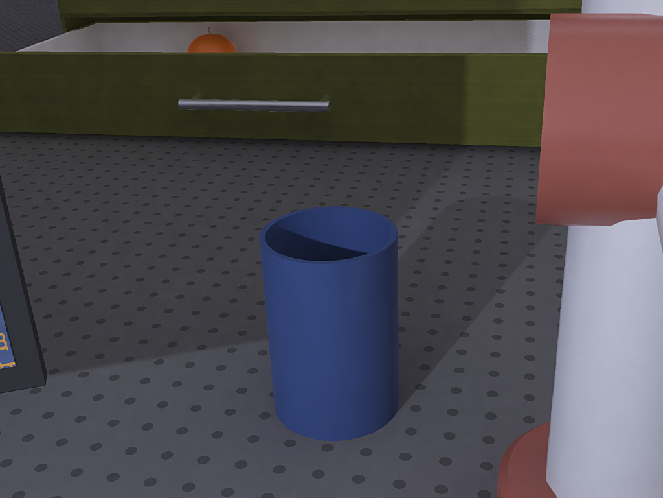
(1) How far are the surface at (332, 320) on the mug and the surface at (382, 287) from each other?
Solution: 3 centimeters.
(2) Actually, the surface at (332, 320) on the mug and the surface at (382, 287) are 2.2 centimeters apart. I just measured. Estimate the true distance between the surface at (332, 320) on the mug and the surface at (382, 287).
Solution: 2.2 centimeters.
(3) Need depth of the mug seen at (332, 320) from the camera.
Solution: 28.4 centimeters.
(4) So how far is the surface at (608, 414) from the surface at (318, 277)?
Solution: 10.7 centimeters.
